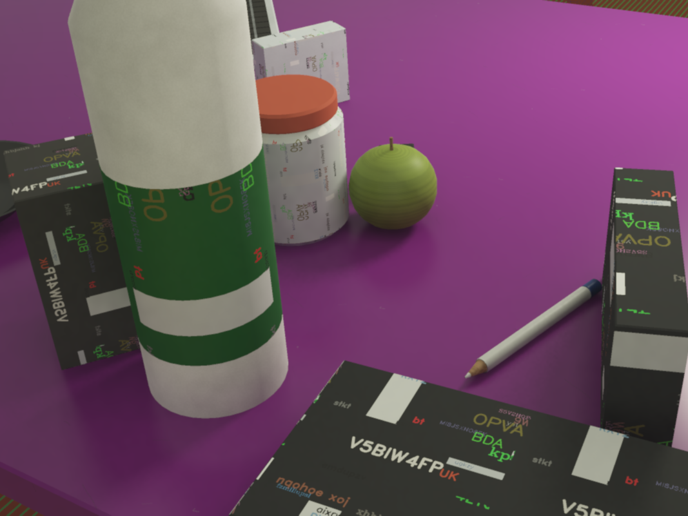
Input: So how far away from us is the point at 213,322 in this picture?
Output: 20.8 inches.
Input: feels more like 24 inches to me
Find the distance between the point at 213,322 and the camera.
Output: 20.8 inches.
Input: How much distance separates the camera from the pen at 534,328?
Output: 23.7 inches.
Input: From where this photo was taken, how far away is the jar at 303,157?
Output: 26.6 inches.
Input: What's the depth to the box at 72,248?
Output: 22.4 inches.
